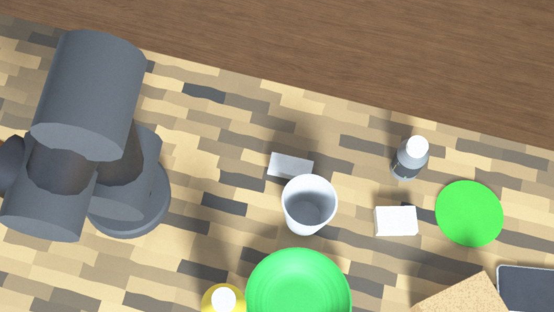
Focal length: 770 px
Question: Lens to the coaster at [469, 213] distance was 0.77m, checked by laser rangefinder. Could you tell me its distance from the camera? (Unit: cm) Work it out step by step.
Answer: Depth ≈ 77.0 cm, as given
Answer: 77.0 cm
